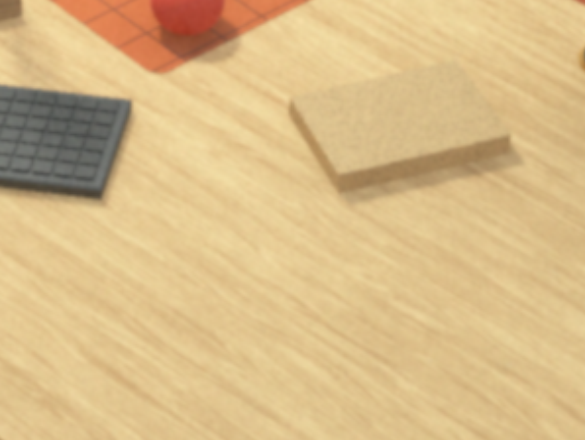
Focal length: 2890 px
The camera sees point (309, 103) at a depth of 256 cm.
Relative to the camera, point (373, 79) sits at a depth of 259 cm.
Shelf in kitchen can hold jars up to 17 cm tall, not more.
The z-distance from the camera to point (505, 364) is 234 cm.
